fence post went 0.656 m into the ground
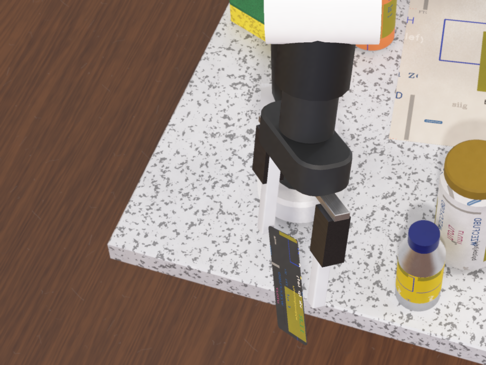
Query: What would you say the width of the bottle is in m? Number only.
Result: 0.044
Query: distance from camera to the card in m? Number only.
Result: 1.057
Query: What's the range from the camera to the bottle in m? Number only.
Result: 1.28
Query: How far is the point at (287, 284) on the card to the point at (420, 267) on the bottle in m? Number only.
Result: 0.26
